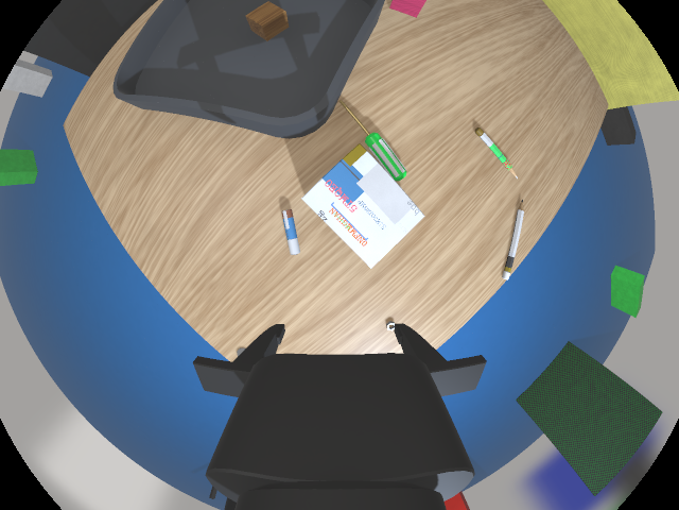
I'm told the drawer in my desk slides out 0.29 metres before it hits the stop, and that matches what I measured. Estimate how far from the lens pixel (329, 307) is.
Approximately 0.253 metres.
